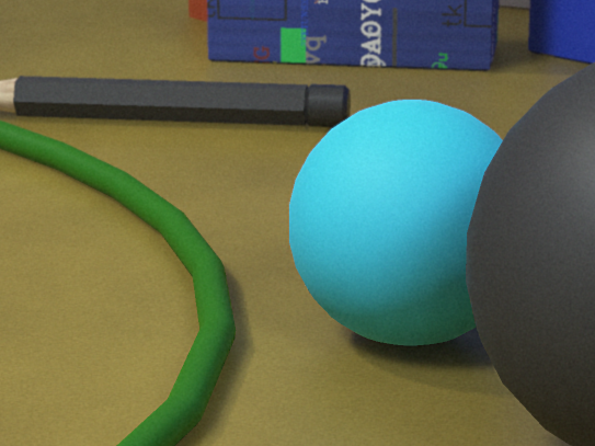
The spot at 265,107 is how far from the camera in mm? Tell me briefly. 459 mm.
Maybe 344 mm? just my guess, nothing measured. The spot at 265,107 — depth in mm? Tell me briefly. About 459 mm.
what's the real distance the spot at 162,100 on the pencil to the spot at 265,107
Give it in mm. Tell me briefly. I get 23 mm.
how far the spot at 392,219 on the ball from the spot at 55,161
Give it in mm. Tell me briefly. It comes to 127 mm.
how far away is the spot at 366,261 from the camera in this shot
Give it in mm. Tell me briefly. 321 mm.
